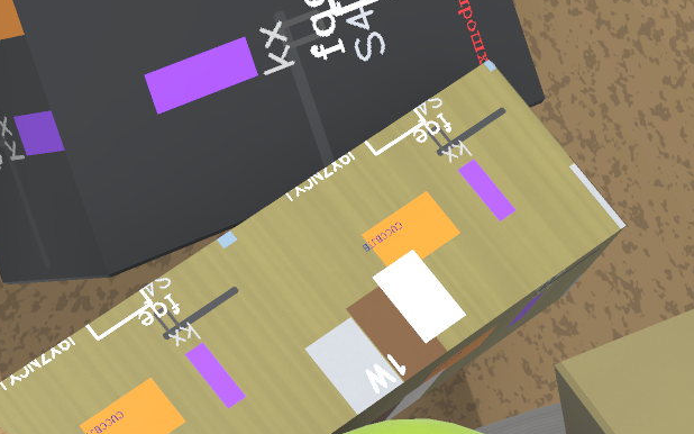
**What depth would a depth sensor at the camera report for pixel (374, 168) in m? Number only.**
0.913

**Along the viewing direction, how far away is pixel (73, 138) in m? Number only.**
0.901

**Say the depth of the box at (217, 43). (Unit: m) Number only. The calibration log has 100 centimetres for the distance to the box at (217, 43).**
1

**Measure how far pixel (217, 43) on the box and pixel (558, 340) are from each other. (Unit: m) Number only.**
0.216

